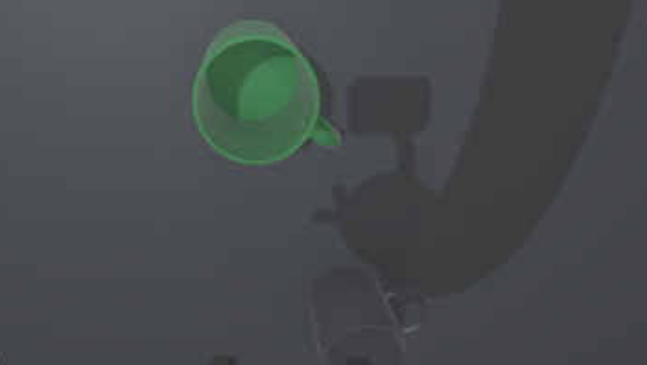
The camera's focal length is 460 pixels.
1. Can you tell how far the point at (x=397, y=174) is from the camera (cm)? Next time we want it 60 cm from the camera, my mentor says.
About 47.3 cm.
